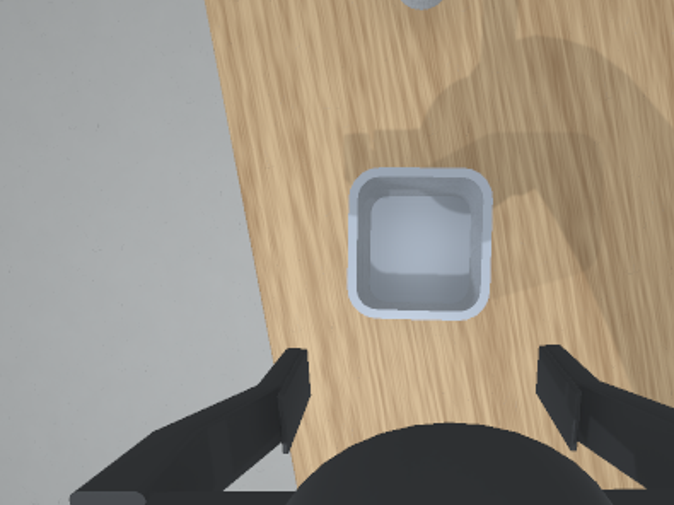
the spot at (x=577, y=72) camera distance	40.1 cm.
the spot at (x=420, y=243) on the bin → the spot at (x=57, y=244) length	112.4 cm.
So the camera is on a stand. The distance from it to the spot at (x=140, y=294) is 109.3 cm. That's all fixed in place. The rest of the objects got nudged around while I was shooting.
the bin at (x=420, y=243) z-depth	38.3 cm.
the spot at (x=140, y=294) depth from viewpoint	109.3 cm.
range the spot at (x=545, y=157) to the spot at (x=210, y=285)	84.1 cm.
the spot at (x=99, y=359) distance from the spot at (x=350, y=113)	96.8 cm.
